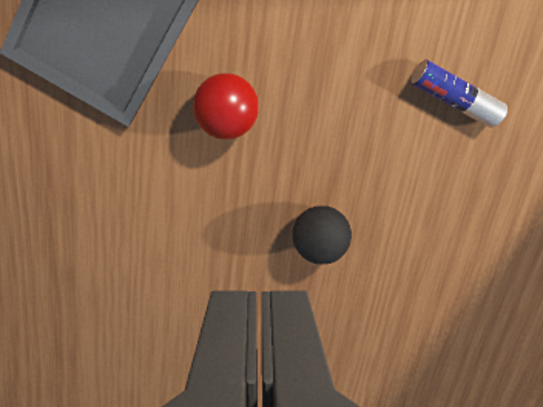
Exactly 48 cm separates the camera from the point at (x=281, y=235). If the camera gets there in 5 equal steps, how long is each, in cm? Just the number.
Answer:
9.6
